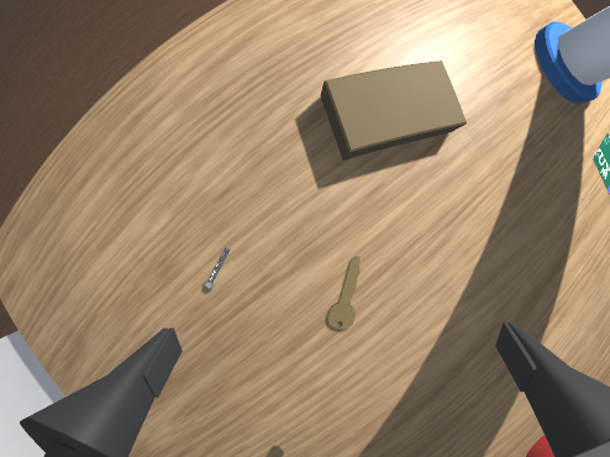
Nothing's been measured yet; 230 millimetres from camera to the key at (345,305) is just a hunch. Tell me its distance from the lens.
207 millimetres

